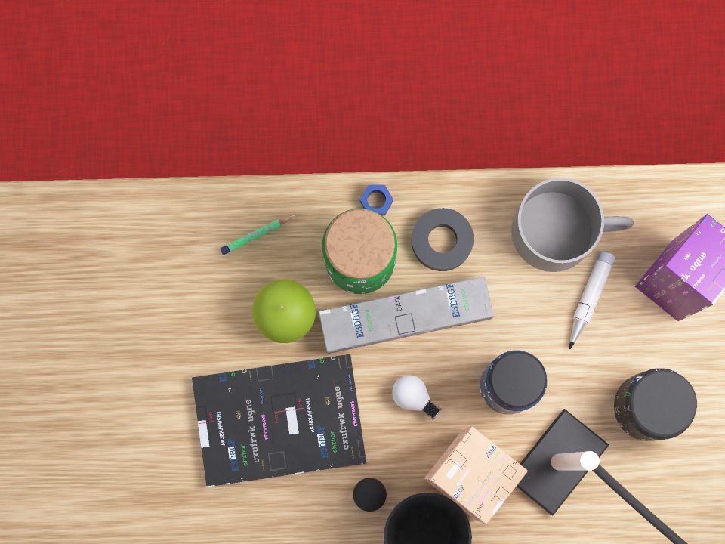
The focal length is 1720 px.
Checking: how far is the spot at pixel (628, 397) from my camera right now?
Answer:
1.79 m
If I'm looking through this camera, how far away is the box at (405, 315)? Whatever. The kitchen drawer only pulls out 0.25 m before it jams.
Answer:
1.86 m
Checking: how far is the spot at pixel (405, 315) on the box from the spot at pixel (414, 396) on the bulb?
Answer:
0.09 m
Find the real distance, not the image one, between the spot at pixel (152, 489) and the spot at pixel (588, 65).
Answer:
1.15 m
